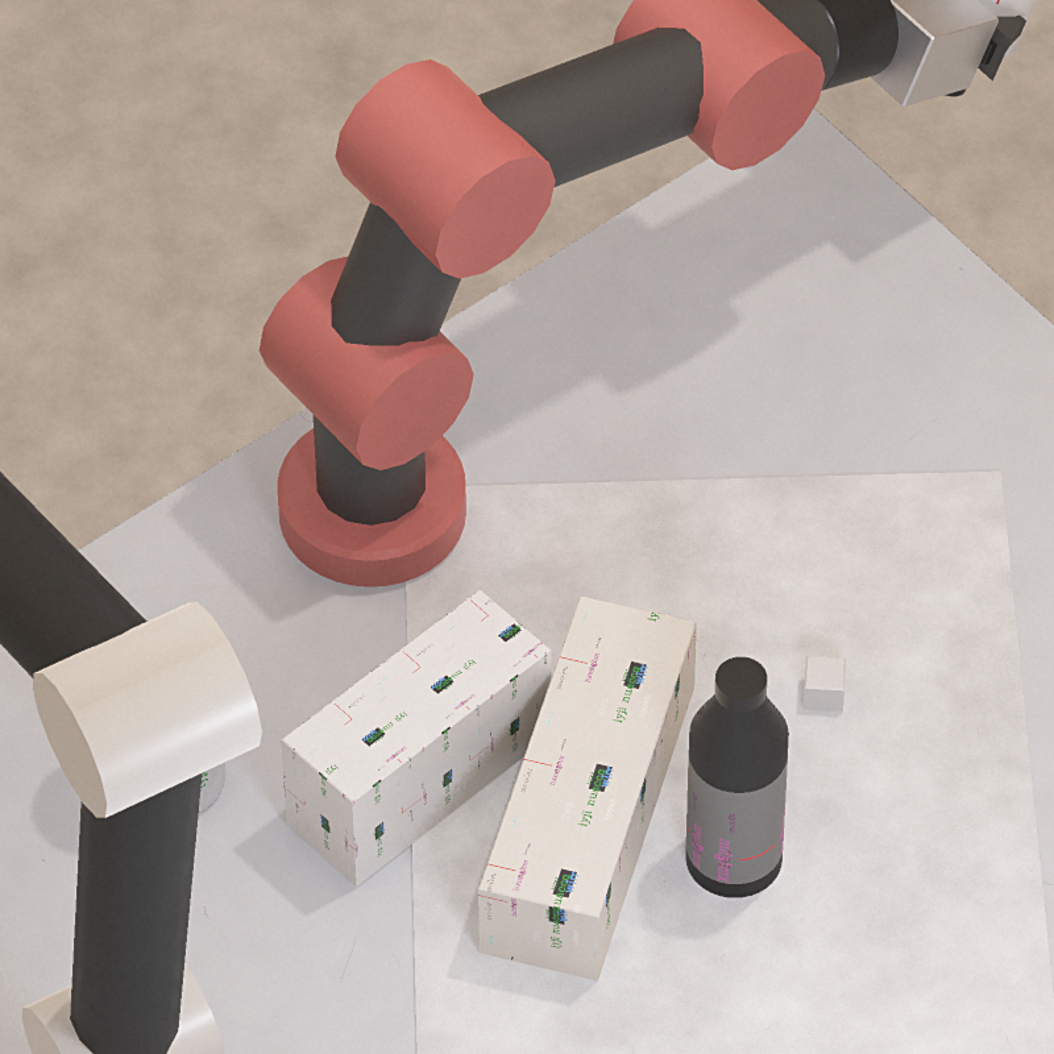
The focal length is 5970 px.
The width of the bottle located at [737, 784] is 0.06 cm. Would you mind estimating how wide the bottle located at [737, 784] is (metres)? It looks closer to 0.06 metres, so I'd double-check that 0.06 cm.
